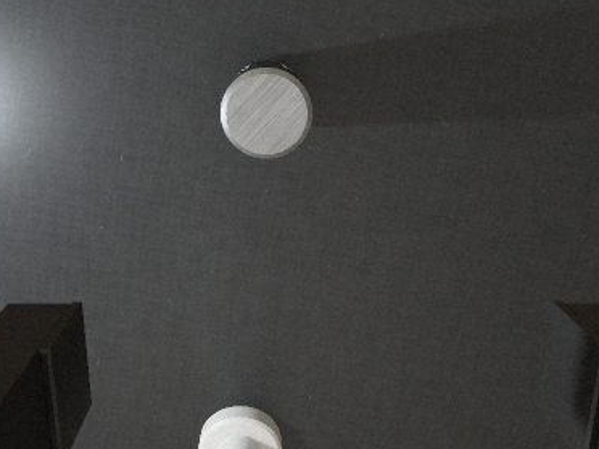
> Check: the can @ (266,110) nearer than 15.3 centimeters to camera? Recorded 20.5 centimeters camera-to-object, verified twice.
no
